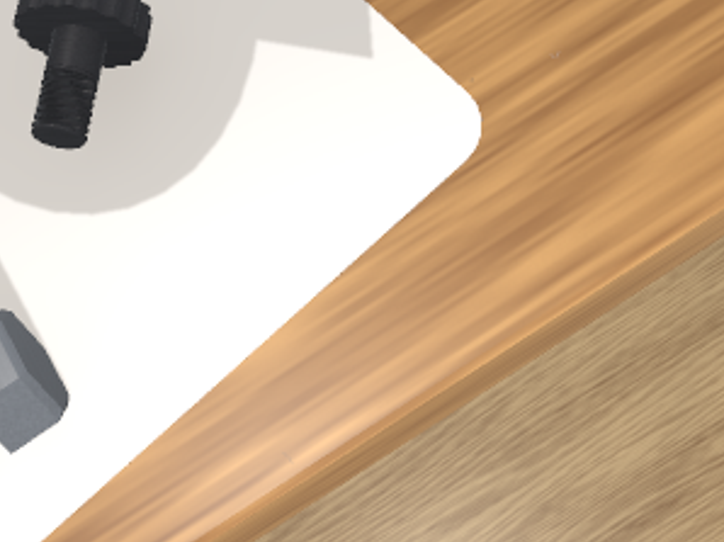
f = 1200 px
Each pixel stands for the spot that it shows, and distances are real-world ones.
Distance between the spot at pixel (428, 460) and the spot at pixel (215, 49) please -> 68 cm
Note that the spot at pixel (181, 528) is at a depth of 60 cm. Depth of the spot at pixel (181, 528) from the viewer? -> 60 cm
